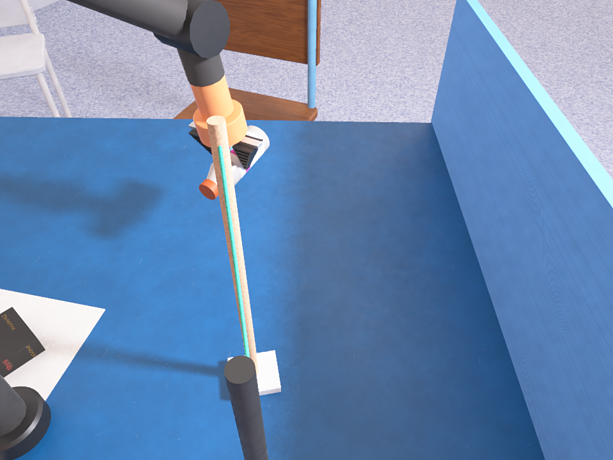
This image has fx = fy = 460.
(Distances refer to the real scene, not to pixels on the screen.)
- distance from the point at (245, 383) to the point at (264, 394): 45 centimeters
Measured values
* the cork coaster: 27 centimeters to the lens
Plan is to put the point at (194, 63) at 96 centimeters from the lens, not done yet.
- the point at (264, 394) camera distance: 62 centimeters
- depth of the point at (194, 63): 56 centimeters
